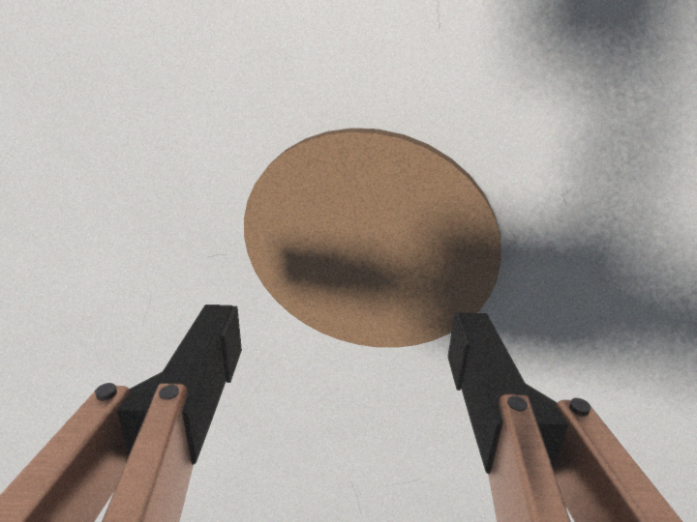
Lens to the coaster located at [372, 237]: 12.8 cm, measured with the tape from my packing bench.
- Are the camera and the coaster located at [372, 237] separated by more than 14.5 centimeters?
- no
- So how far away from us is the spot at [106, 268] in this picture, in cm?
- 16.4 centimeters
